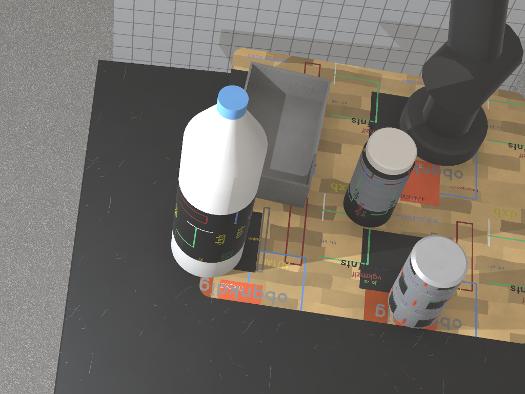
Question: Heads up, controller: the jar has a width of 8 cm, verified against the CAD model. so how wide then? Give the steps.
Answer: Actual size ≈ 8.0 cm, as given
Answer: 8.0 cm
